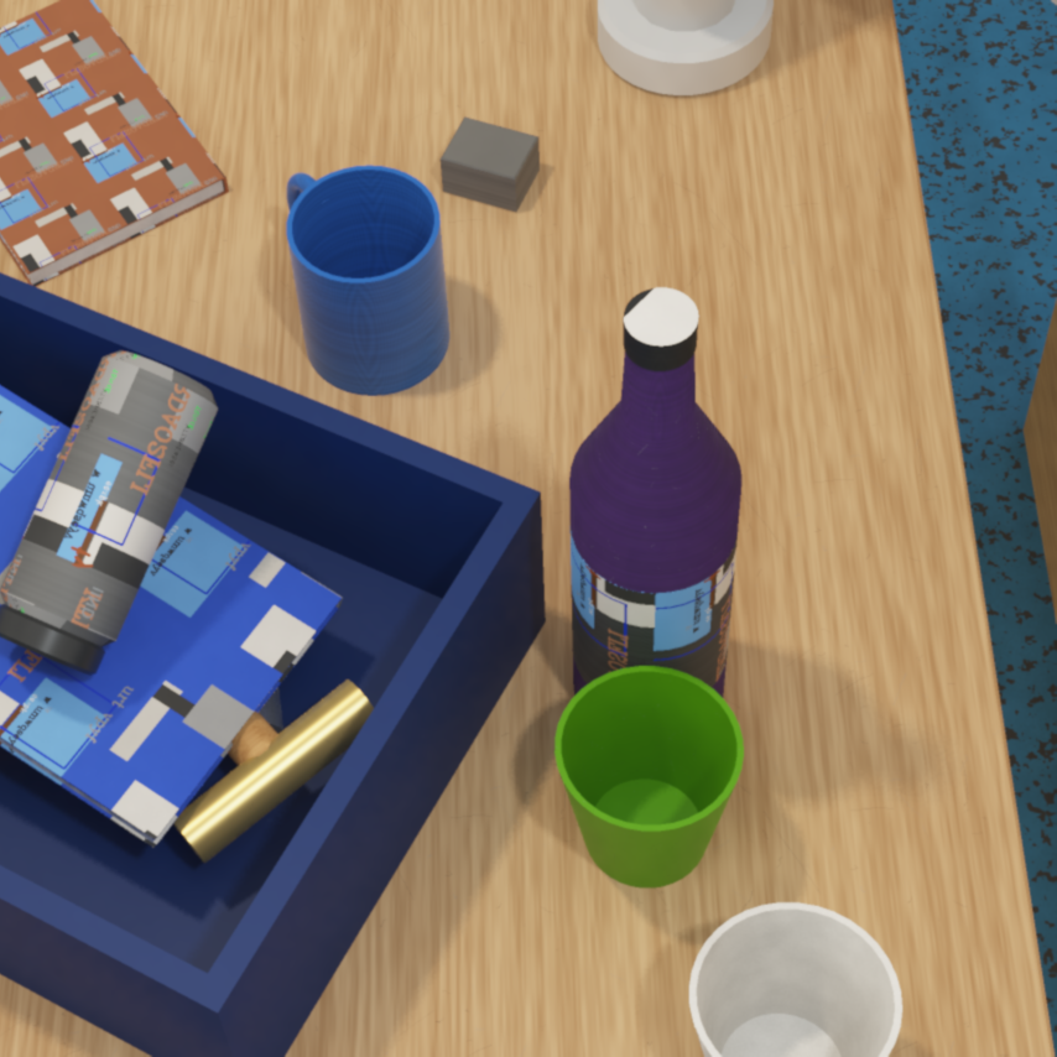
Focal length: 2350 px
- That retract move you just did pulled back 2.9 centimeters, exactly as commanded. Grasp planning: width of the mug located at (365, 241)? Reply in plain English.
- For the mug located at (365, 241), the width is 8 centimeters.
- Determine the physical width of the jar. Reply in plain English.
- The physical width of the jar comes out to 5.9 centimeters.
